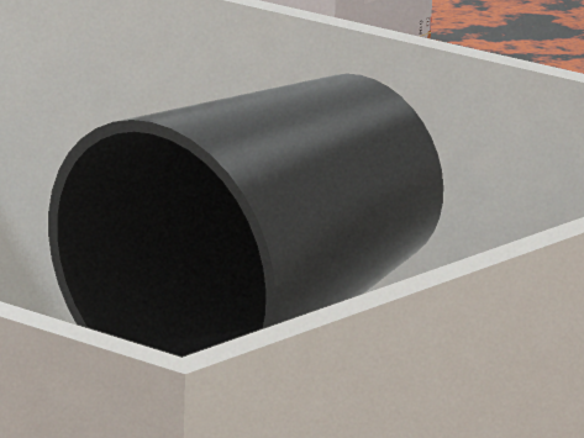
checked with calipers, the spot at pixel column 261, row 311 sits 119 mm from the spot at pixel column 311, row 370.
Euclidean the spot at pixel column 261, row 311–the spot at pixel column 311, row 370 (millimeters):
119
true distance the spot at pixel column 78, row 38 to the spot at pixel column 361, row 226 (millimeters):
180
